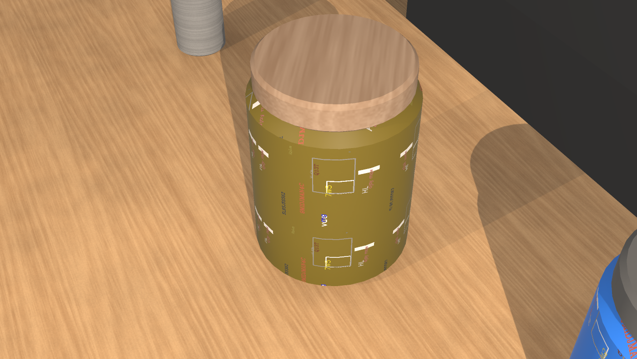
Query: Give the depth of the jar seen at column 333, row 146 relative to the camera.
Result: I'd estimate 32.7 centimeters.
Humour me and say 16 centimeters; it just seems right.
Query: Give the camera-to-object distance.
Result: 32.7 centimeters from the camera.
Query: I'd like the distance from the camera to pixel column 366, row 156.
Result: Maybe 33.3 centimeters.
